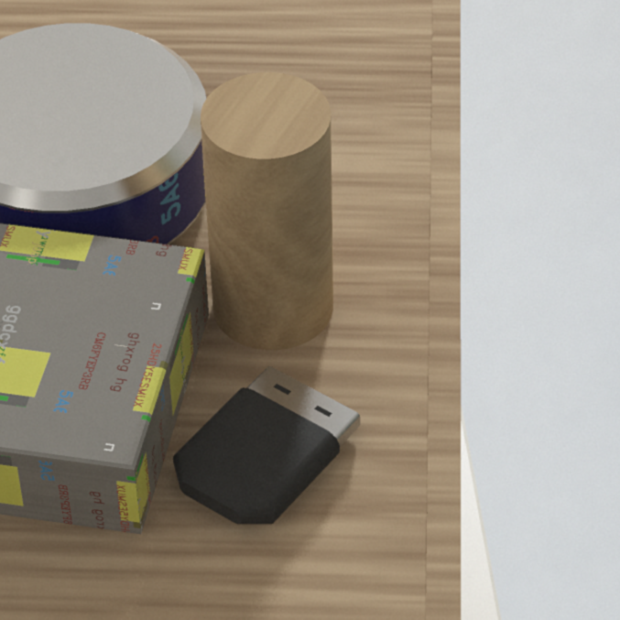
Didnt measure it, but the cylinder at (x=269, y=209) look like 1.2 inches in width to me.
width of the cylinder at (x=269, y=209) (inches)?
About 1.4 inches.

